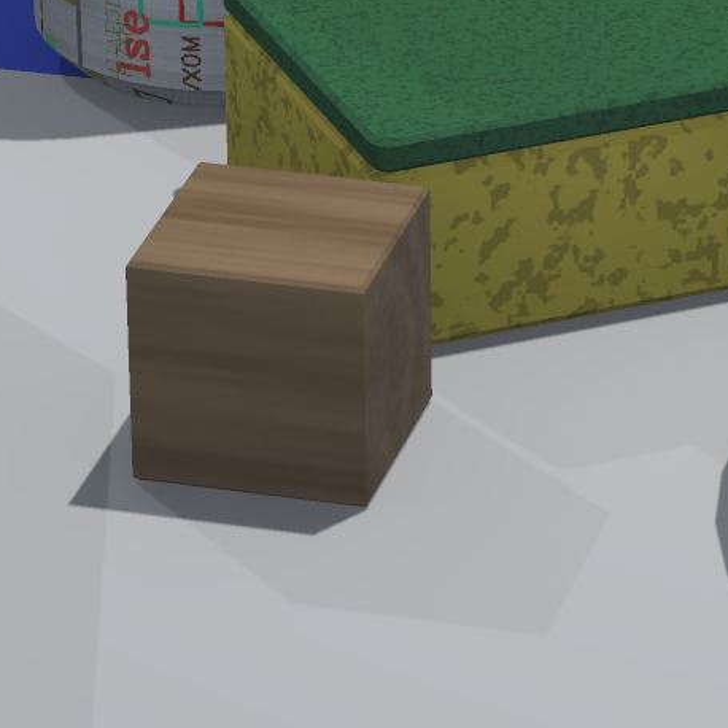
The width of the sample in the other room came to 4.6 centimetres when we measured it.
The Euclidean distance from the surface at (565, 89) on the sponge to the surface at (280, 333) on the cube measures 8.2 centimetres.
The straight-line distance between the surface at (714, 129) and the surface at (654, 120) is 1.1 centimetres.
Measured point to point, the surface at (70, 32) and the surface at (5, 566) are 17.5 centimetres apart.
